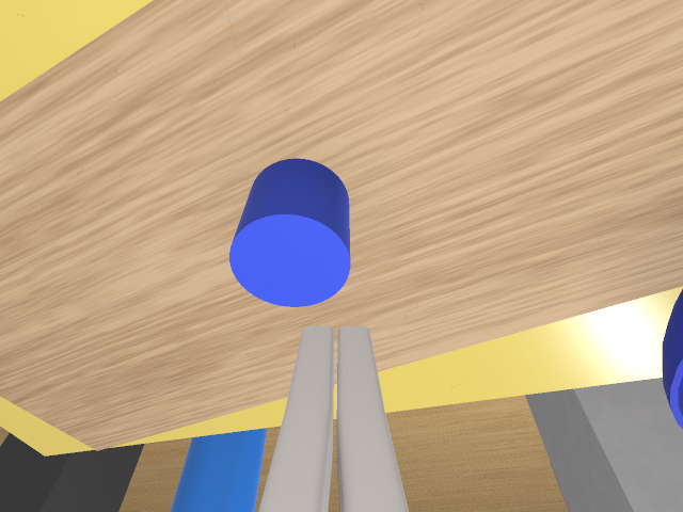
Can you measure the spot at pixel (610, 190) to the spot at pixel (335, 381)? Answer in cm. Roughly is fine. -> About 18 cm.
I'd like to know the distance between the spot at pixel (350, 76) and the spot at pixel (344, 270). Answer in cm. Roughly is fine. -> About 7 cm.
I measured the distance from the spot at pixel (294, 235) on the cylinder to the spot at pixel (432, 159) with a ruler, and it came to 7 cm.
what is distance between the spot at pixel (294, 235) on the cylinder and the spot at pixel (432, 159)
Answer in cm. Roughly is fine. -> 7 cm.
